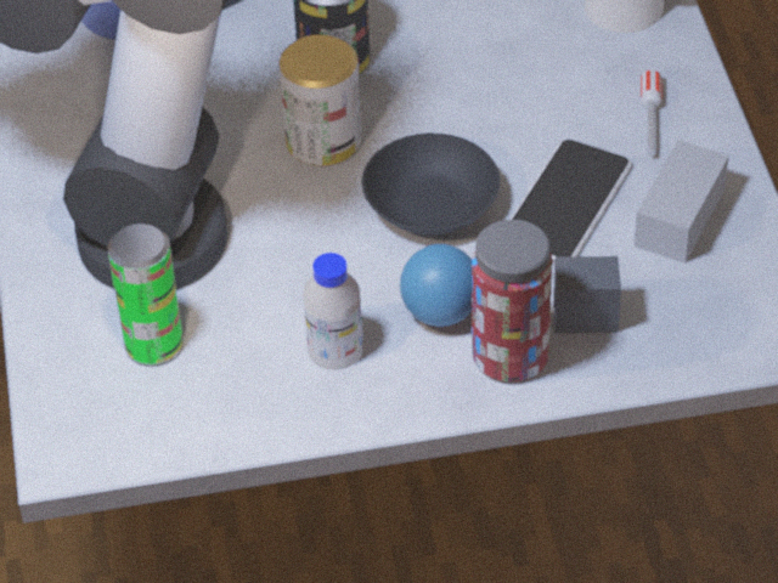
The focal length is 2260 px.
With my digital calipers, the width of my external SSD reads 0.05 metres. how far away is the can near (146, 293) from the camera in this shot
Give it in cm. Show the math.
Actual size ~ 5.2 cm
Endpoints: (116, 298), (175, 290)
Size in pixels = sqrt((175 - 116)**2 + (298 - 290)**2) = 60 px
Distance = focal length * actual size / size in pixels = 2260 * 5.2 / 60 = 195.9 cm
